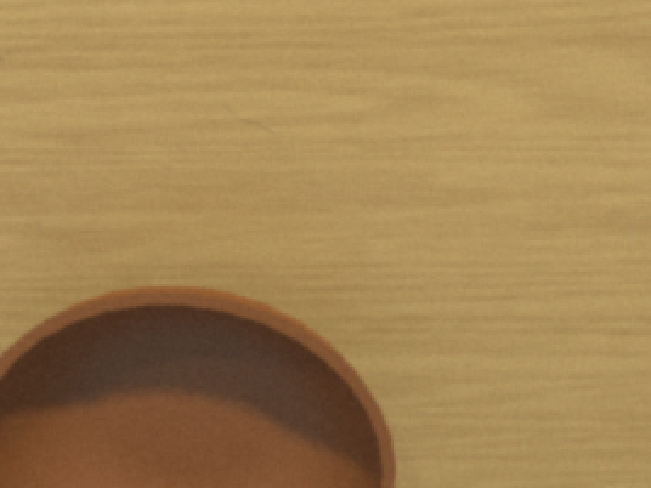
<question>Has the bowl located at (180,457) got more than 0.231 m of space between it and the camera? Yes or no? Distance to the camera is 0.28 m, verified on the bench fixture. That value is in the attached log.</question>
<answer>yes</answer>
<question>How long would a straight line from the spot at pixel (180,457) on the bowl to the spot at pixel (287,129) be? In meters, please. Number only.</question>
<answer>0.118</answer>
